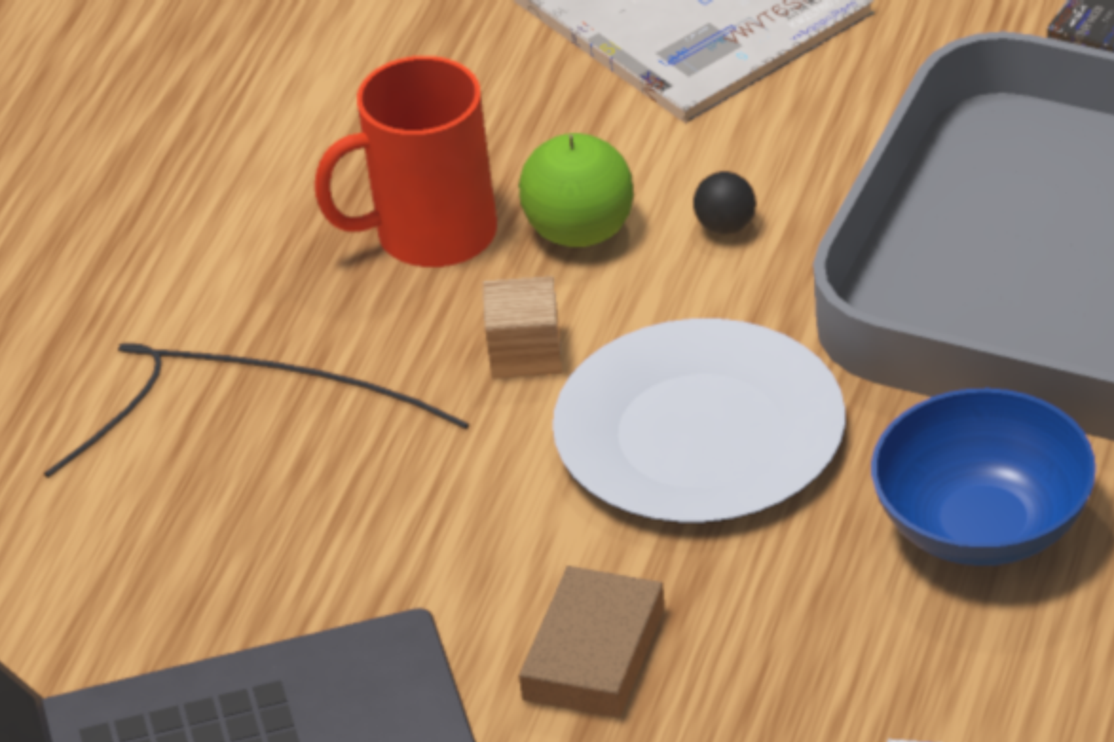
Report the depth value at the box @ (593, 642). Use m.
roughly 2.11 m
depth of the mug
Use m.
roughly 2.29 m
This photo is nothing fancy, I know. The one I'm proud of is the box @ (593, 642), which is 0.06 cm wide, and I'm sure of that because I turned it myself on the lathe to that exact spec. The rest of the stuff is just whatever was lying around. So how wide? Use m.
It looks closer to 0.06 m, so I'd double-check that 0.06 cm.
